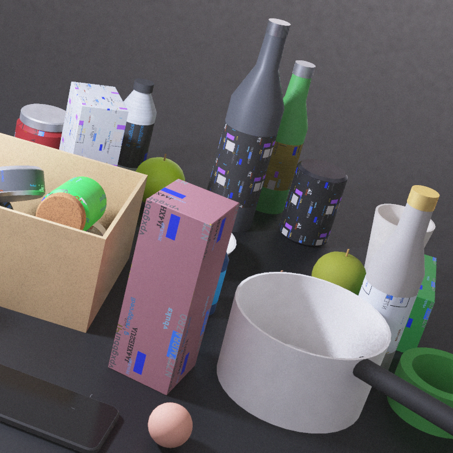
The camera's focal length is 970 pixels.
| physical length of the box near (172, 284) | 8 in |
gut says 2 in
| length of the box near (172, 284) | 8 in |
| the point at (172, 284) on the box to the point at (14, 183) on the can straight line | 11 in |
